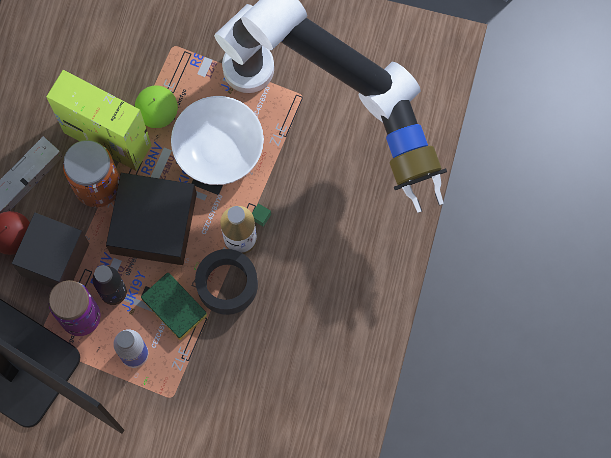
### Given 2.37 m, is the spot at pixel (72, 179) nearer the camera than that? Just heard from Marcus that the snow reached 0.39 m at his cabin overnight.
no

